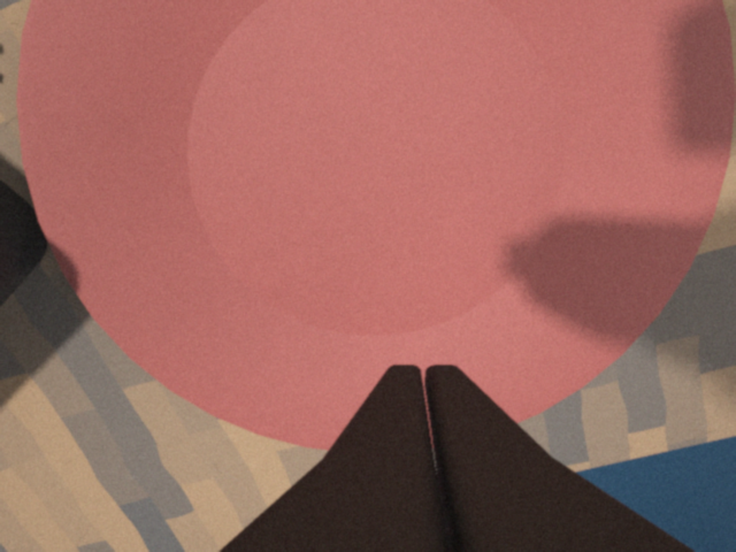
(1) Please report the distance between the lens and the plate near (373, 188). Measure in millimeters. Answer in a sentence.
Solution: Along the camera's viewing axis, the plate near (373, 188) is 222 mm out.
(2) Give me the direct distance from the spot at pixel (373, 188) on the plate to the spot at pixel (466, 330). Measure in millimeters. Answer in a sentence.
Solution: Taking depth into account, the spot at pixel (373, 188) on the plate and the spot at pixel (466, 330) are 75 mm apart.
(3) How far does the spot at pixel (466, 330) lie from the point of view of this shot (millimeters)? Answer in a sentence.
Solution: The spot at pixel (466, 330) sits 248 mm from the camera.
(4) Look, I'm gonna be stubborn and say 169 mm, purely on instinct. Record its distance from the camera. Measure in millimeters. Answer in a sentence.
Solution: In camera coordinates, the spot at pixel (466, 330) has a depth of 248 mm.
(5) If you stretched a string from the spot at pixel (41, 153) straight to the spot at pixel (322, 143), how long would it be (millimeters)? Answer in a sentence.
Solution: The direct distance between the spot at pixel (41, 153) and the spot at pixel (322, 143) works out to 98 mm.
